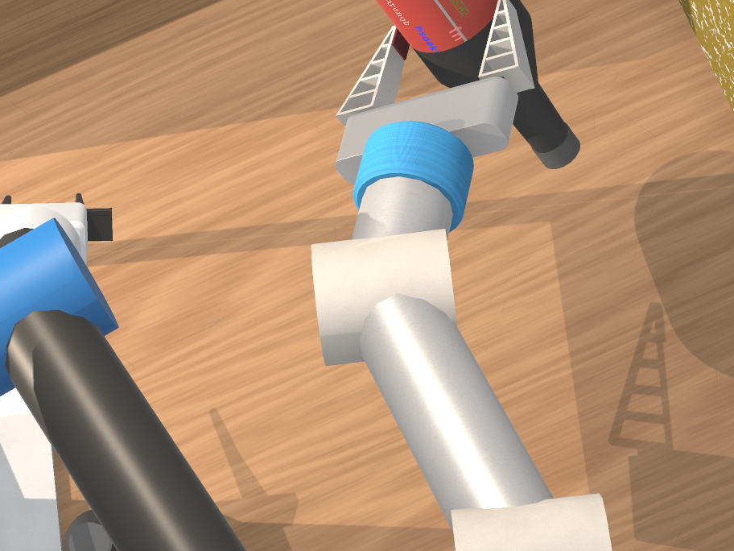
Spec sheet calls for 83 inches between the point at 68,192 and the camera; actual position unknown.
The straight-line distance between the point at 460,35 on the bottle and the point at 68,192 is 20.5 inches.
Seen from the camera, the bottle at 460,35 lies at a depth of 54 inches.
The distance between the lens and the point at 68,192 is 70.1 inches.
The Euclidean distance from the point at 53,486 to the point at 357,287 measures 23 inches.
